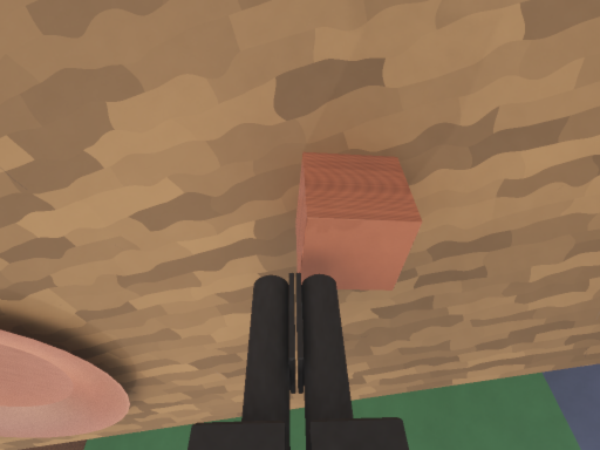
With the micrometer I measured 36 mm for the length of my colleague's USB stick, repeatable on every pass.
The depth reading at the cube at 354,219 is 142 mm.
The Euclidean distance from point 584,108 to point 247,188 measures 157 mm.
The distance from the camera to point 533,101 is 158 mm.
